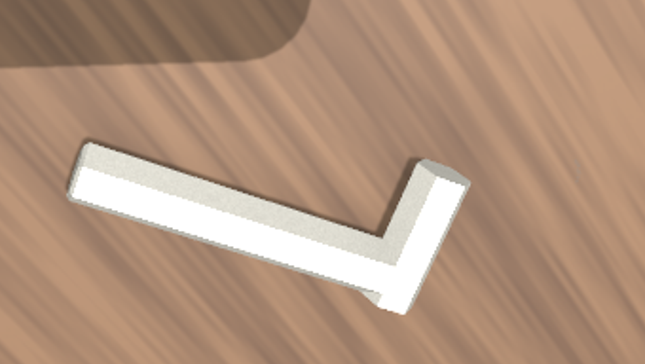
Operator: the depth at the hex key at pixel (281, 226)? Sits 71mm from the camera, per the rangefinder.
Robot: 71mm
